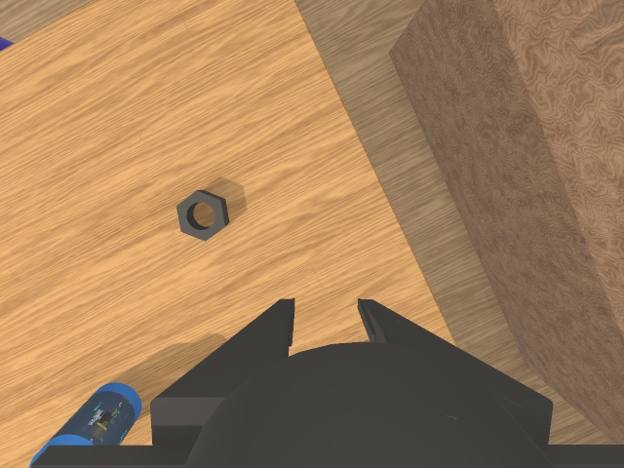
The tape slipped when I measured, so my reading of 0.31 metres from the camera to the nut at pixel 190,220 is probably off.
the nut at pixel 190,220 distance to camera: 0.33 metres.
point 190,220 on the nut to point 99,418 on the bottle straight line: 0.183 metres.
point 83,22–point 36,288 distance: 0.239 metres.
